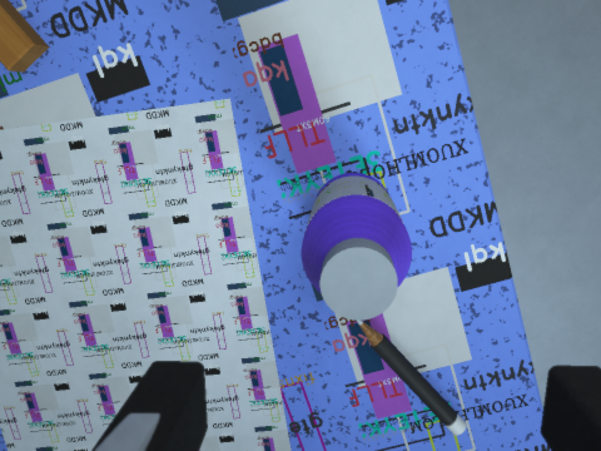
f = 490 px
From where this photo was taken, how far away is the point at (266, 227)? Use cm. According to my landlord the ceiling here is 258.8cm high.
31.6cm.
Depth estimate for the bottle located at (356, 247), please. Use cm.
18.3cm.
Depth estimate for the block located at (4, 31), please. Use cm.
28.4cm.
